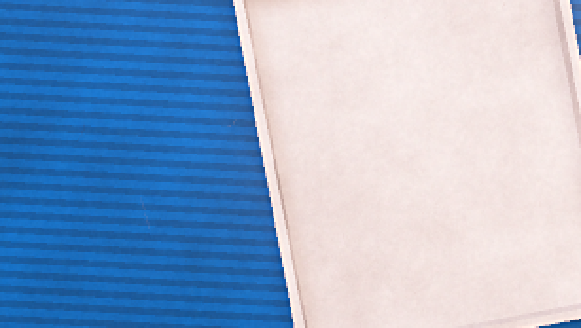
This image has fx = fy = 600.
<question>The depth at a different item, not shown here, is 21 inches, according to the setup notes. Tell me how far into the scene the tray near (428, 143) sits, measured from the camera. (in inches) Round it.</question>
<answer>Its depth is about 14 inches.</answer>
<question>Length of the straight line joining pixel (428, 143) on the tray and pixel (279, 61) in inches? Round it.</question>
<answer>It's about 4 inches.</answer>
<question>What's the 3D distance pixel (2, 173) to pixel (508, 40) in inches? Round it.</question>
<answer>Approximately 12 inches.</answer>
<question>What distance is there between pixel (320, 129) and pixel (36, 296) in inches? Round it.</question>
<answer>Roughly 8 inches.</answer>
